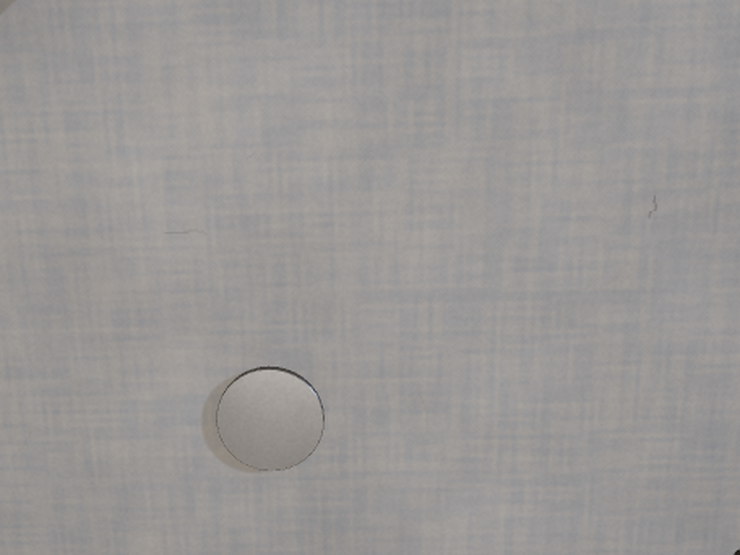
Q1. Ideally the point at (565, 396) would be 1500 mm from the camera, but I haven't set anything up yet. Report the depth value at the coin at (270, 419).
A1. About 140 mm.

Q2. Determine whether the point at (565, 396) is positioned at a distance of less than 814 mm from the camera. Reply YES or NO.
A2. YES

